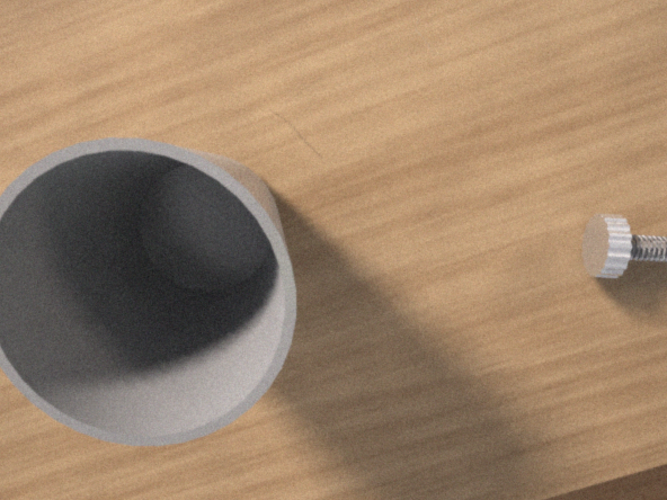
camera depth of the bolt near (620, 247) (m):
0.22
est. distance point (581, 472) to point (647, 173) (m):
0.13
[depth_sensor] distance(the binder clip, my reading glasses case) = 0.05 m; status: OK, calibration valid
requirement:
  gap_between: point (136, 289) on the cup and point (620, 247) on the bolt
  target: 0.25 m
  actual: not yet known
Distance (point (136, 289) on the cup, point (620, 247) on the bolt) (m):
0.17
